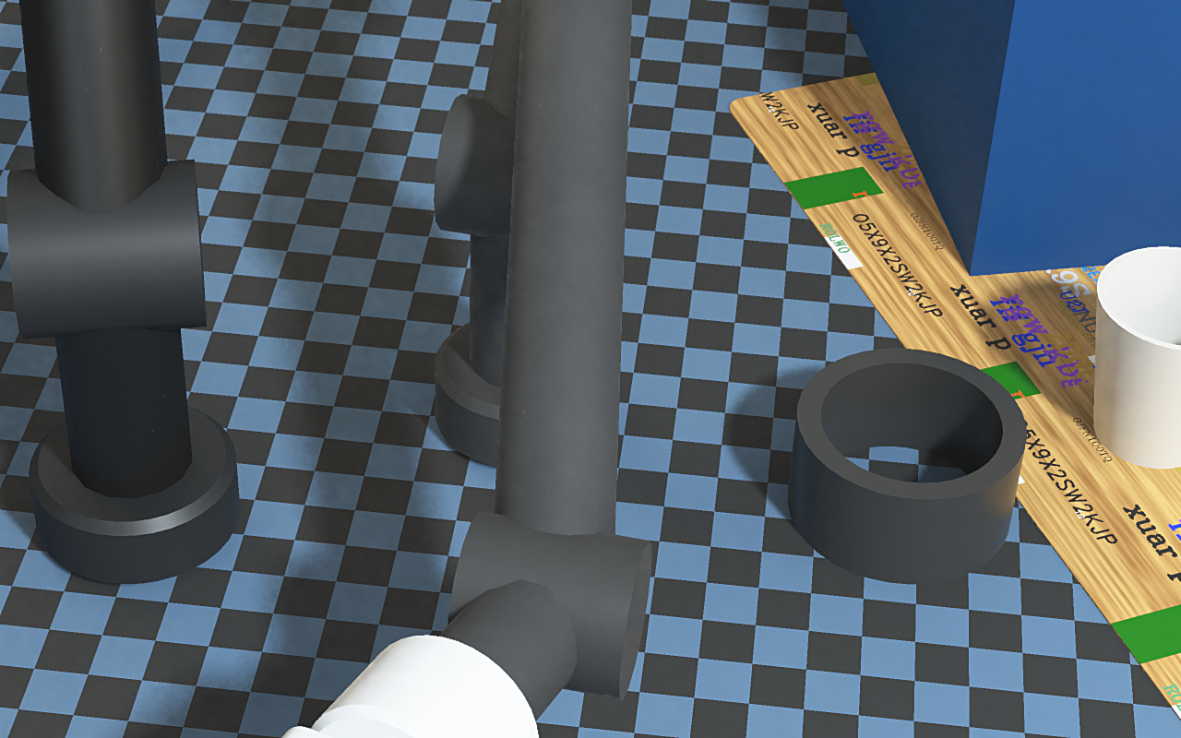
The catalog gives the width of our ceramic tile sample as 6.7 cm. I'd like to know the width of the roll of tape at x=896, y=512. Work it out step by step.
Depth ≈ 104.1 cm
Opposite edges: (792, 444), (1017, 487)
Apparent size = √((1017 - 792)² + (487 - 444)²) = 229 px
Focal length ≈ 2520 px
Physical size = depth · apparent size / focal length = 104.1 · 229 / 2520 = 9.5 cm
